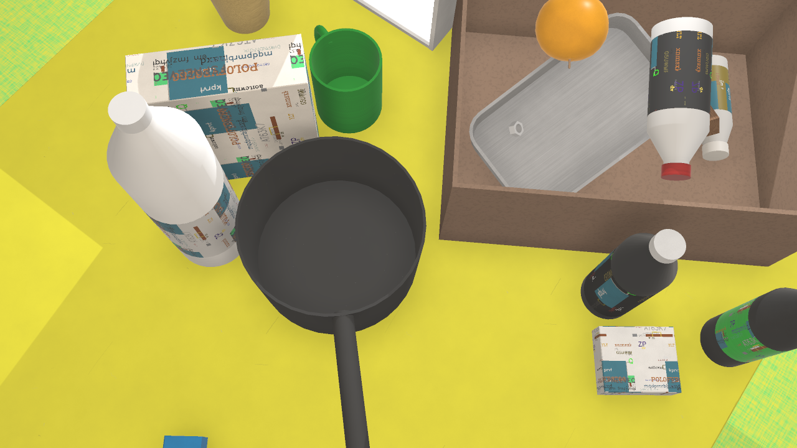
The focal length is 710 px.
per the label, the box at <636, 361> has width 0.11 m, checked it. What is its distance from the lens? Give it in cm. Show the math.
Actual span ≈ 11.0 cm (given)
Endpoints: (594, 360), (677, 360)
Apparent span = 677 - 594 = 83 px
Depth = focal length × actual span / apparent span = 710 × 11.0 / 83 = 94.1 cm
